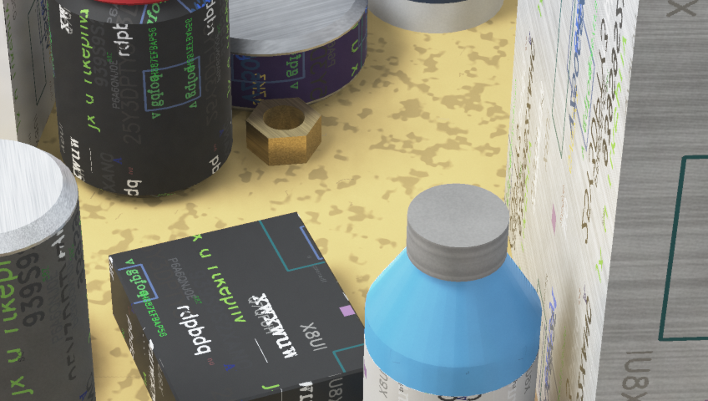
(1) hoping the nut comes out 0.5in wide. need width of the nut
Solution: About 1.1in.
